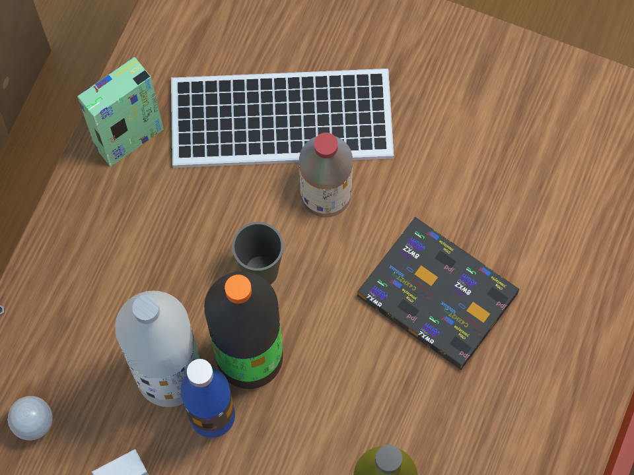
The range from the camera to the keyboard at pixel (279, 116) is 2.35 m.
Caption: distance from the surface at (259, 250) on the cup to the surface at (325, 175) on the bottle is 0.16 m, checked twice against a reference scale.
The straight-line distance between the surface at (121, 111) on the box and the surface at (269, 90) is 0.24 m.
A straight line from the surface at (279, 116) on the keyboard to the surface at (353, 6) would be 0.2 m long.
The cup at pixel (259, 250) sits 2.29 m from the camera.
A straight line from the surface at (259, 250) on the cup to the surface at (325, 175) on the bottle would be 0.16 m long.
